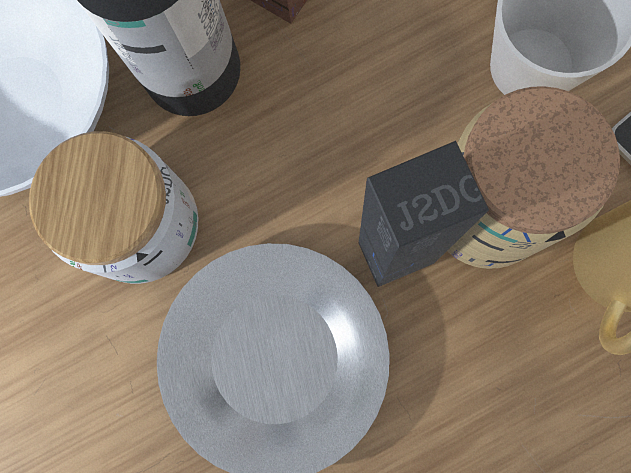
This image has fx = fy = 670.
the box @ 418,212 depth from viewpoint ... 29.9 cm
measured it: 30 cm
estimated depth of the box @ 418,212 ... 30 cm
